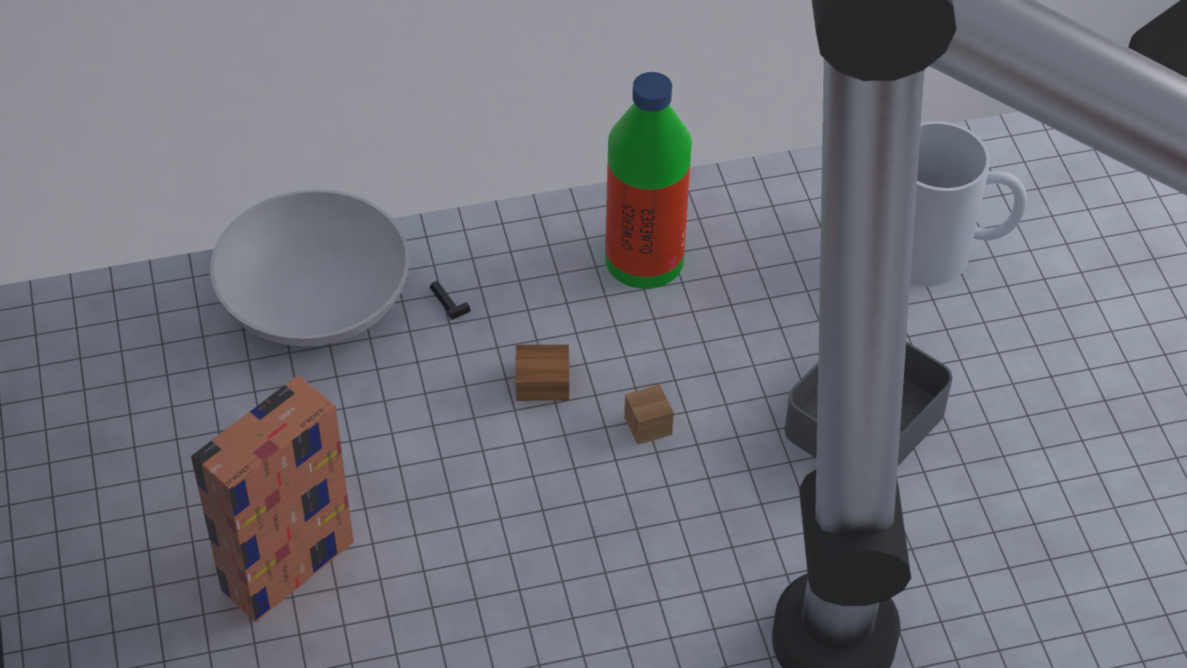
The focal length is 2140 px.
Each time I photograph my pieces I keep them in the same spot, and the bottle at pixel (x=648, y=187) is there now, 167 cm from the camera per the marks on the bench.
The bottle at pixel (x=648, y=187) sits 167 cm from the camera.
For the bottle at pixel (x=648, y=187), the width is 6 cm.
